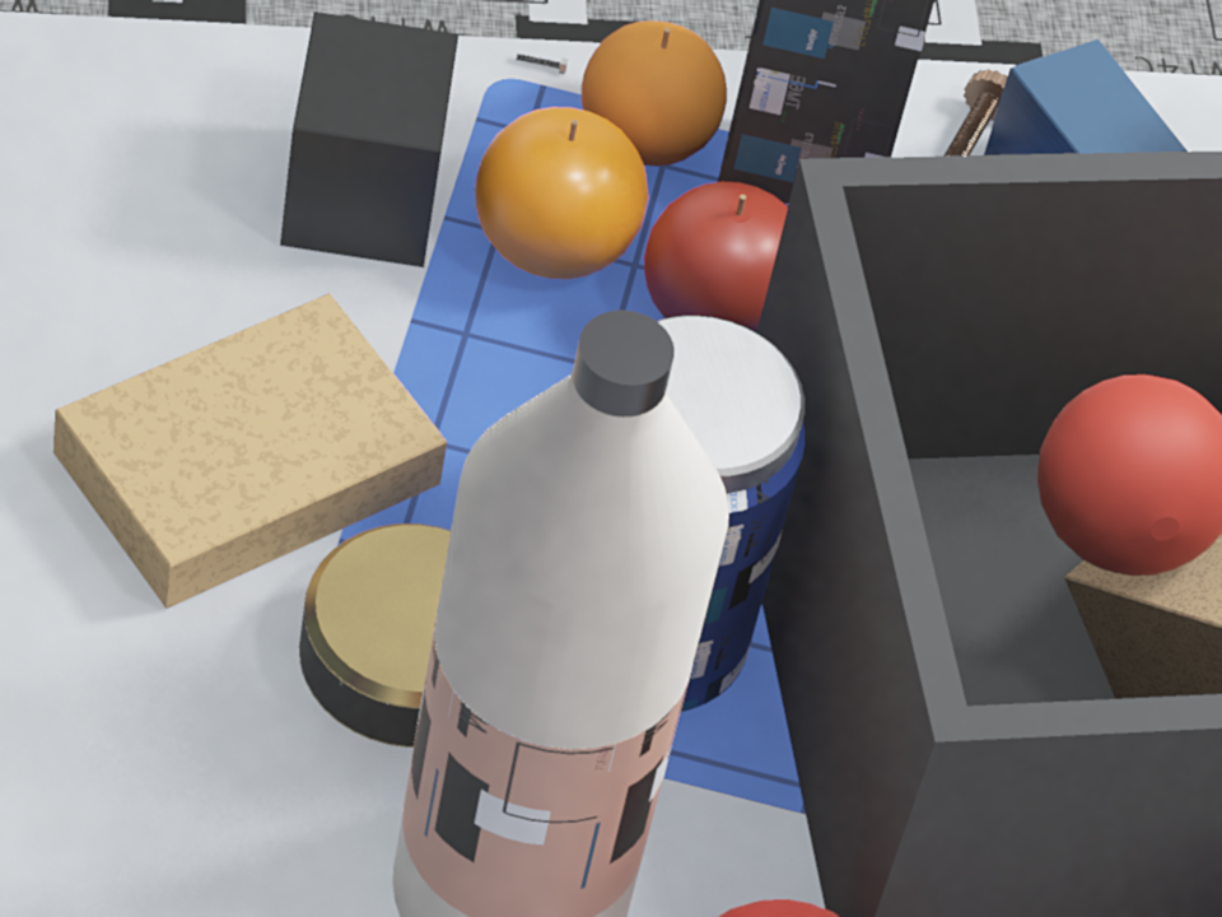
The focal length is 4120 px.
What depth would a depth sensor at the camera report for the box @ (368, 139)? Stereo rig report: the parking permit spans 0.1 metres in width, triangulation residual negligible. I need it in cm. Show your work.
True size: about 5.9 cm
Endpoints: (293, 128), (441, 150)
Size in the image = sqrt((441 - 293)^2 + (150 - 128)^2) = 150 px
Distance = focal length * true size / size in the image = 4120 * 5.9 / 150 = 162.1 cm
